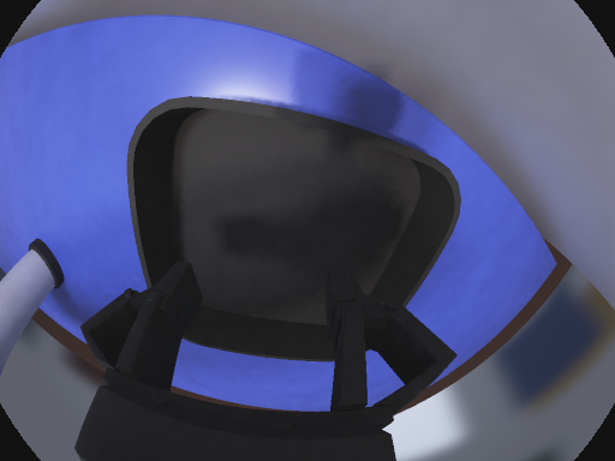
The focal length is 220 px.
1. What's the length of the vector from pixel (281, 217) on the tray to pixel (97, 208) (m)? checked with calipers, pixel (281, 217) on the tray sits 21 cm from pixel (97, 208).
0.21
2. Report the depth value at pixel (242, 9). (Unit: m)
0.119
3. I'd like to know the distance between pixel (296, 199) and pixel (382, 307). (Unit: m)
0.113
